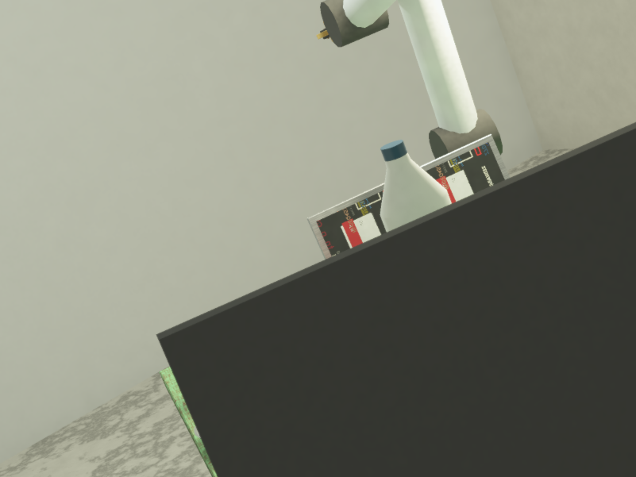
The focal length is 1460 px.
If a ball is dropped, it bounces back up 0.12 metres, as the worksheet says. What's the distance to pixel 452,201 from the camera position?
2.15 metres

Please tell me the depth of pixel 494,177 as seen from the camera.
2.17 metres

